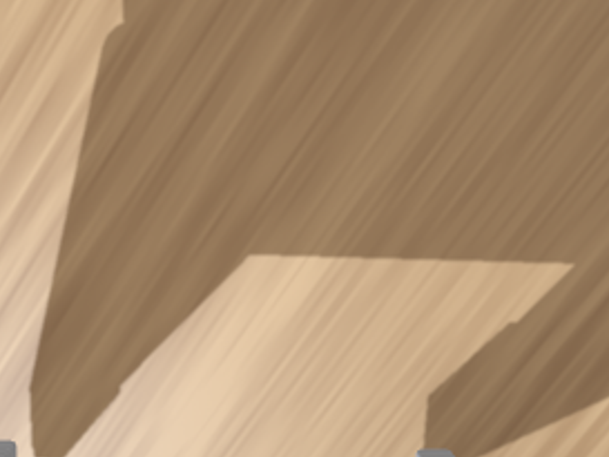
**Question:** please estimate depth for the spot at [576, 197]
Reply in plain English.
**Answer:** I'd say 120mm.

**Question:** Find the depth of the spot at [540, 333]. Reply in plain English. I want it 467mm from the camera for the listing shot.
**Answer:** 122mm.

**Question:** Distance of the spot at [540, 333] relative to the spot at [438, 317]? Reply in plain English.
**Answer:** Around 18mm, point to point.

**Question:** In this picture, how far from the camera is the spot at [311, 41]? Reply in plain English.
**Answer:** Its depth is about 113mm.

